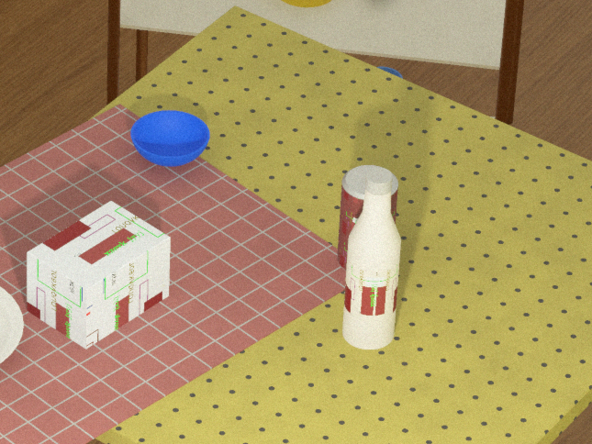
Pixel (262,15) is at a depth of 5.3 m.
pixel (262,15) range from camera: 5.3 m.
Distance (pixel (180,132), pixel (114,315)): 0.34 m.
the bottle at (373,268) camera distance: 3.85 m.
